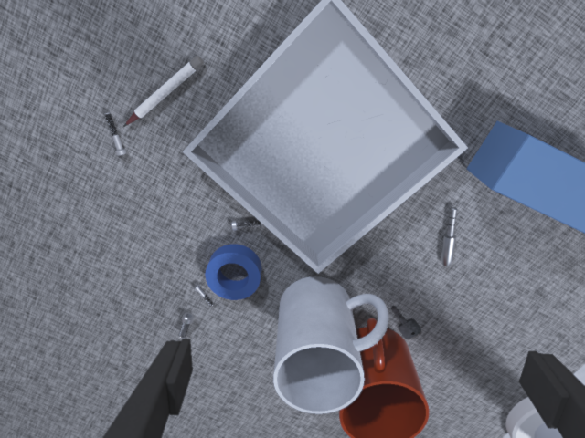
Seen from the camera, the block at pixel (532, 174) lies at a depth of 34.3 cm.
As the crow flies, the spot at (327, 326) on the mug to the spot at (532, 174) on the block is 20.9 cm.
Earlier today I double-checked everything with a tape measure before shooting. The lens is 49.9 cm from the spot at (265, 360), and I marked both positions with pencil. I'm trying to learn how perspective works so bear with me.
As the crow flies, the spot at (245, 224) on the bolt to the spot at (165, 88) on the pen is 14.4 cm.
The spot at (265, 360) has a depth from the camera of 49.9 cm.
